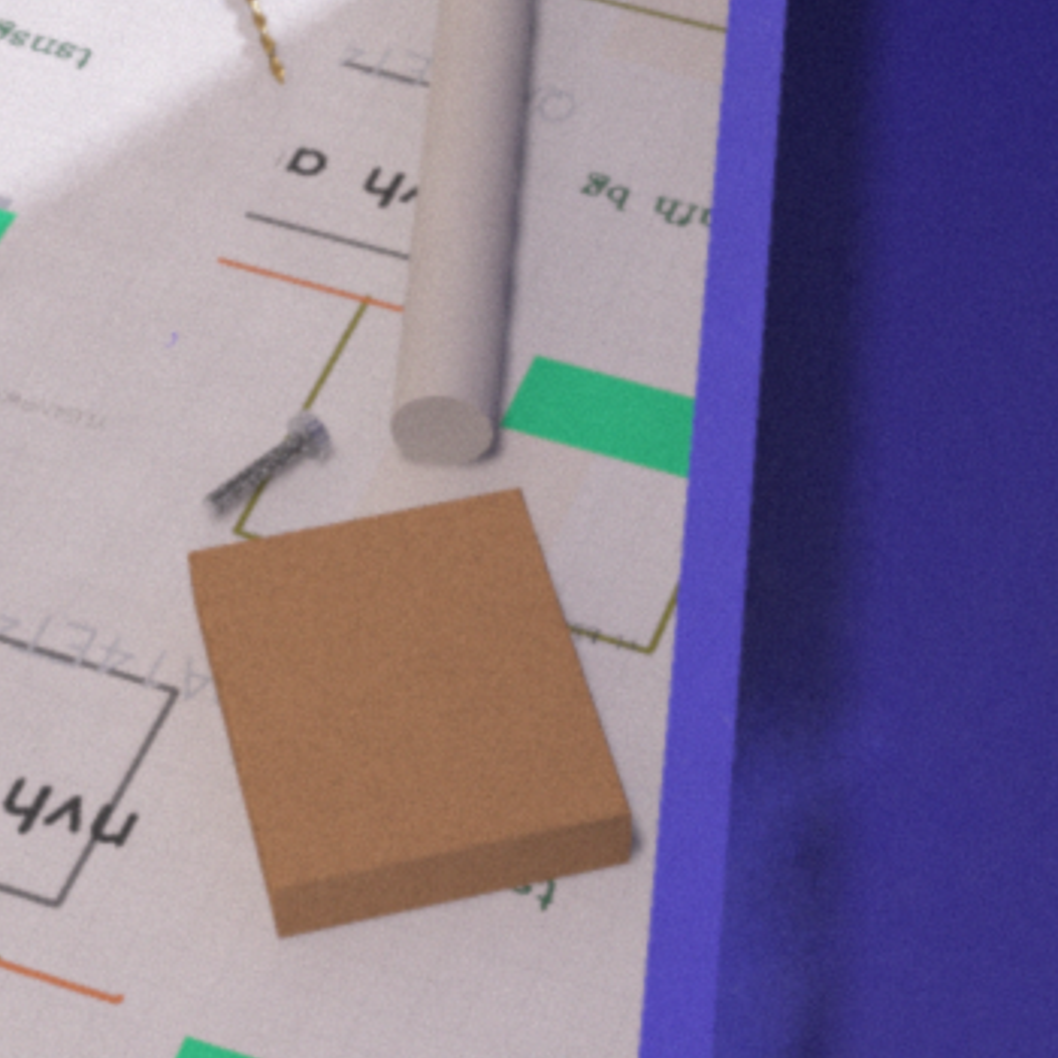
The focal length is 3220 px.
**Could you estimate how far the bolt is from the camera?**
about 77.8 cm

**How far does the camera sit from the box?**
about 71.2 cm

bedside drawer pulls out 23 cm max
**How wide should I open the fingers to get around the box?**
about 8 cm

